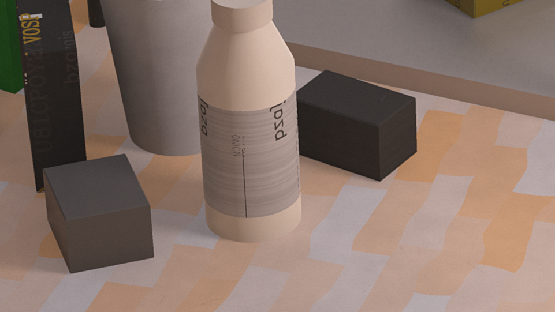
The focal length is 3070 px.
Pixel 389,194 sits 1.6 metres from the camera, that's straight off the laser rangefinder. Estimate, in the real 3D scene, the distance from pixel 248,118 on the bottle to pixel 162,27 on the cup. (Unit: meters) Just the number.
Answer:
0.09
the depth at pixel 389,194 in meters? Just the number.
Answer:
1.6
